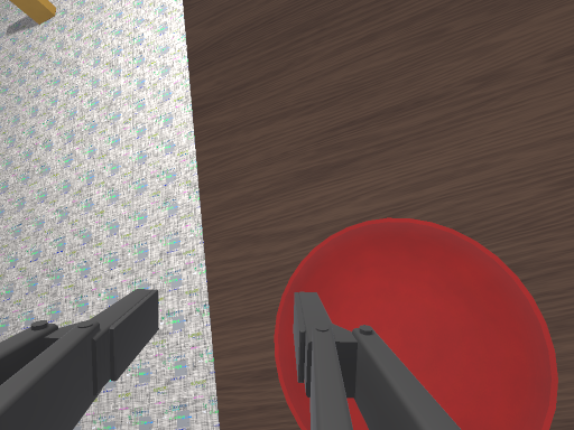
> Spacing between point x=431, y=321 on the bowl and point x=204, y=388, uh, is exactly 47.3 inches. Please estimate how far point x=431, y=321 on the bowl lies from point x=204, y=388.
47.3 inches
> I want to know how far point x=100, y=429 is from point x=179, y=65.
about 72.3 inches
